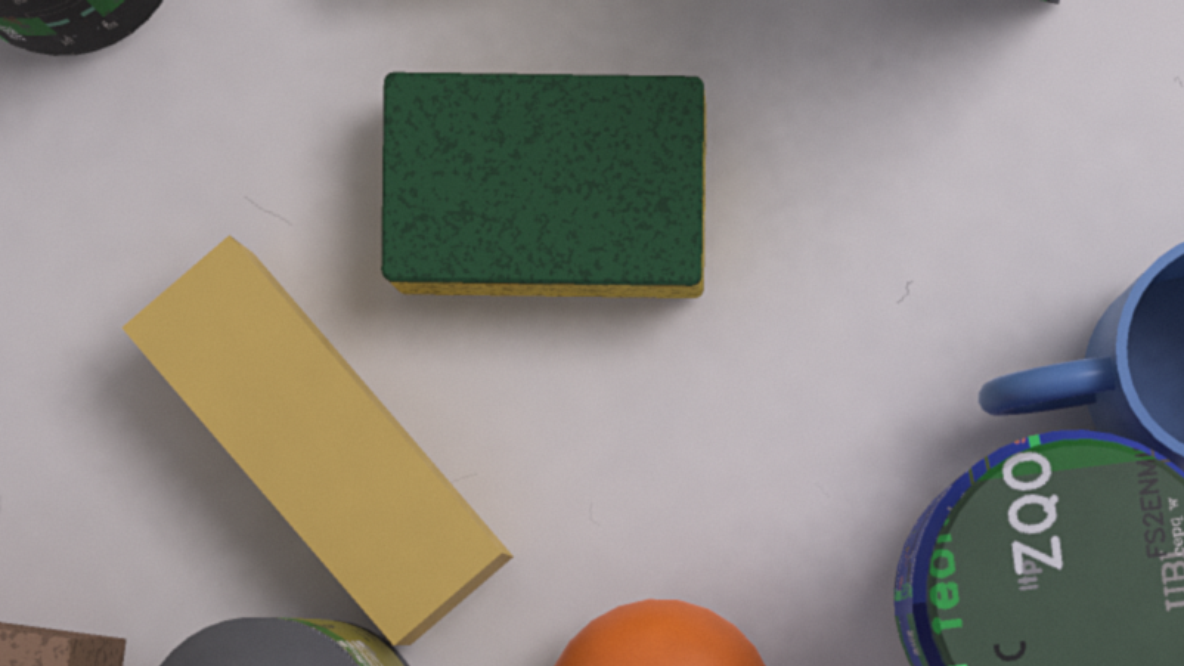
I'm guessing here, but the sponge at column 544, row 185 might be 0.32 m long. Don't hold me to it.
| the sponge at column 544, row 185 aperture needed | 0.07 m |
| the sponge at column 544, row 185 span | 0.1 m |
